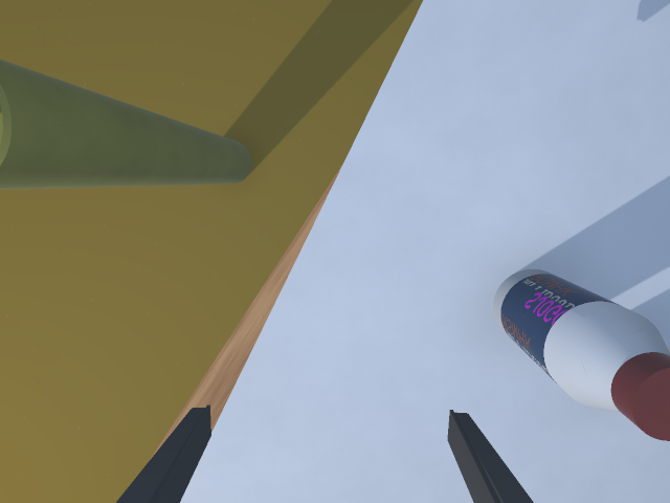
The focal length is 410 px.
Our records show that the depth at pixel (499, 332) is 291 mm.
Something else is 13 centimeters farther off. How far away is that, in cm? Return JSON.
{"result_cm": 42.1}

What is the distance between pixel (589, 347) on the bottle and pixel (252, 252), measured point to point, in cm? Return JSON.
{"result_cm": 80.4}

